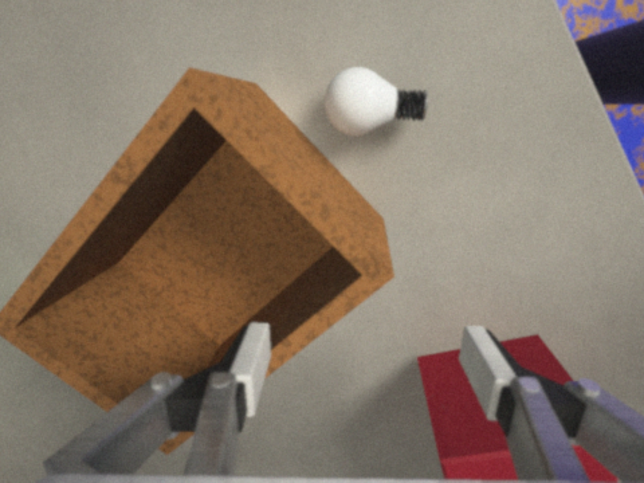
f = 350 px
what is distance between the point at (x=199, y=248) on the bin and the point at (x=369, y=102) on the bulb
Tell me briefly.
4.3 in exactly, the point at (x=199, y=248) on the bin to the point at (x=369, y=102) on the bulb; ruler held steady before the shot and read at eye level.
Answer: 4.3 in, as you mentioned.
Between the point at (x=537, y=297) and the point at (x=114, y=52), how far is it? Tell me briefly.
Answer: It comes to 8.9 in.
